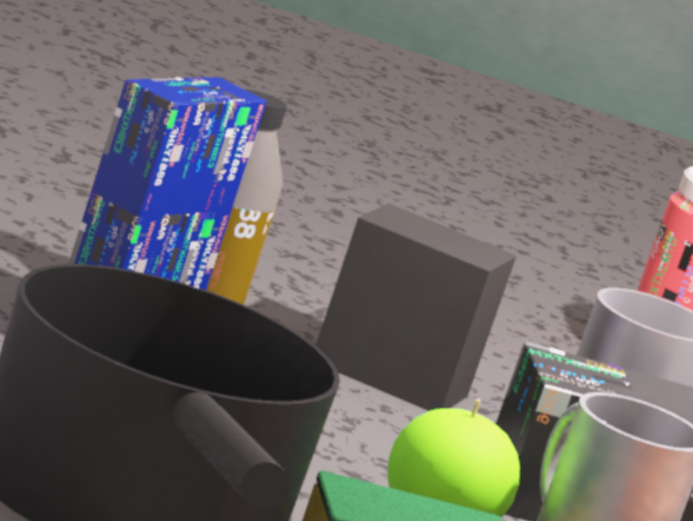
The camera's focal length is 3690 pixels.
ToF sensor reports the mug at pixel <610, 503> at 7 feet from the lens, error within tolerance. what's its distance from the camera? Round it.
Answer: 7 feet
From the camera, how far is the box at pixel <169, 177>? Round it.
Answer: Around 7 feet
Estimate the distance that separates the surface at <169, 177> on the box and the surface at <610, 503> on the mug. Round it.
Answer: Around 1 foot
